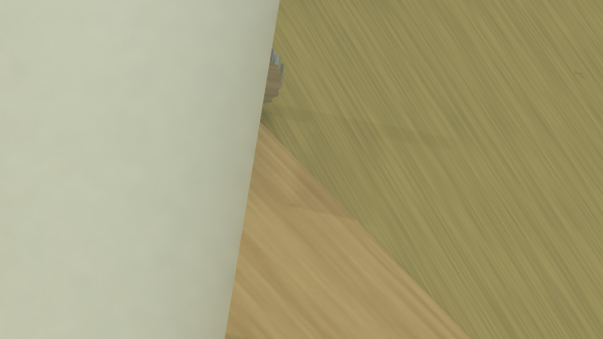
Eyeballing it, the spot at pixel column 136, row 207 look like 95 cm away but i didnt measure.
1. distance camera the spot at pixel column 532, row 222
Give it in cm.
65.4 cm.
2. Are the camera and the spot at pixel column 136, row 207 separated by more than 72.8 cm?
No.
